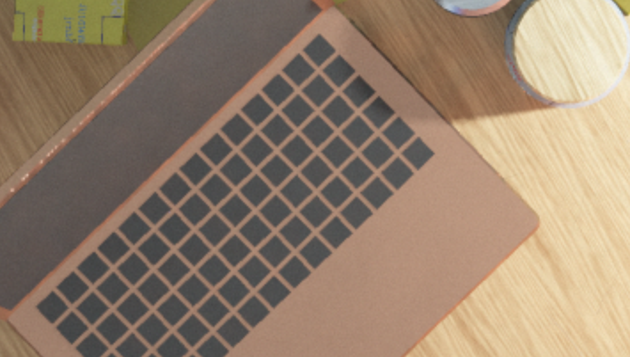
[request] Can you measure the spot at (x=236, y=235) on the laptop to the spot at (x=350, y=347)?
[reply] 0.3 feet
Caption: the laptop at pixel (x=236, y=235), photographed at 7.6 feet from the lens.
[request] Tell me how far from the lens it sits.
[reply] 7.6 feet
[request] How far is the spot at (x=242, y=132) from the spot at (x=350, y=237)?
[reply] 0.3 feet
